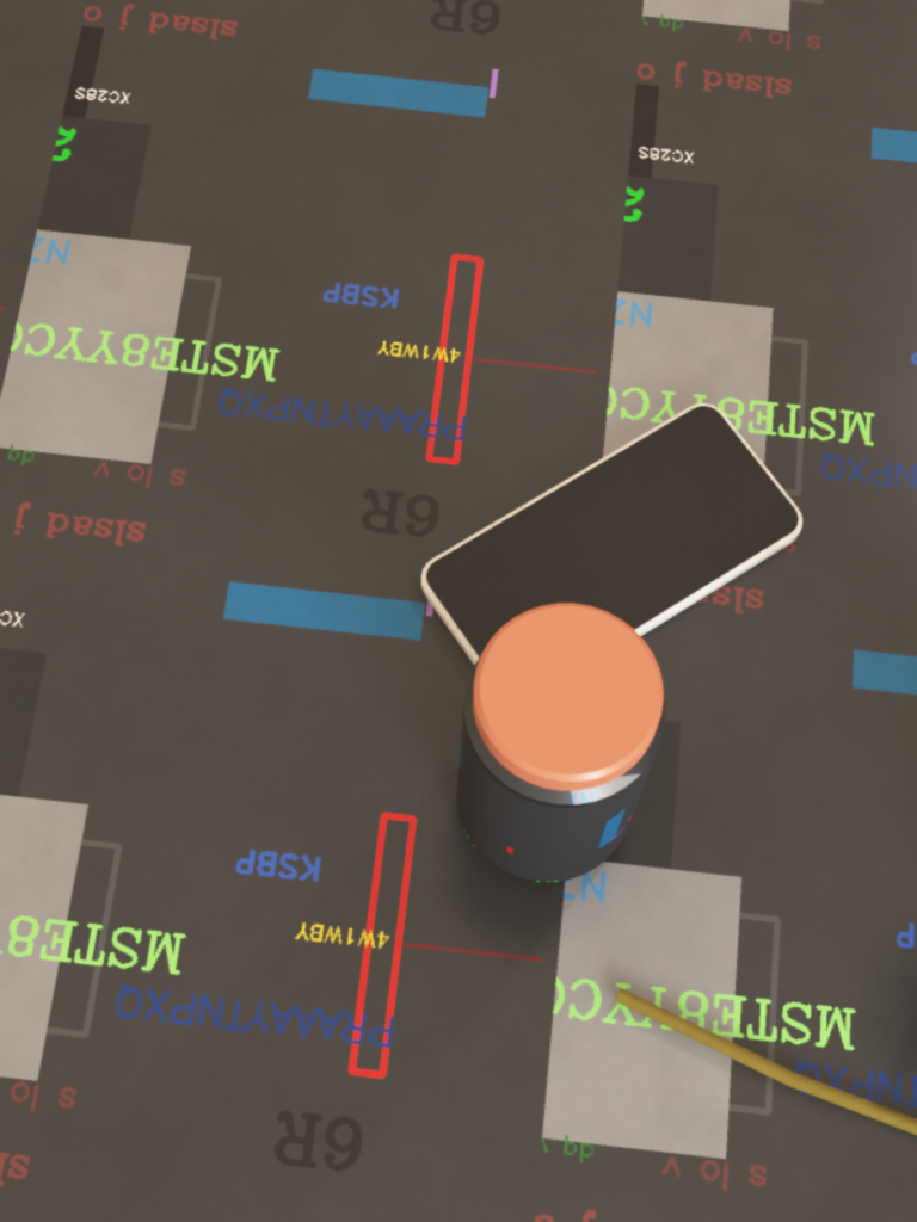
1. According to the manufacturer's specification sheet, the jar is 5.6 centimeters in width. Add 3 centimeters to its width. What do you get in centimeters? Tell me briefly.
It works out to 8.6 centimeters.
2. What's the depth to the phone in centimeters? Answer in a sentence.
The camera sees the phone at a depth of 70.6 centimeters.
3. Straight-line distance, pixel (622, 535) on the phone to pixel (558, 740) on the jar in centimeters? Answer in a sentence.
Measured in 3D, the distance from pixel (622, 535) on the phone to pixel (558, 740) on the jar is 15.4 centimeters.
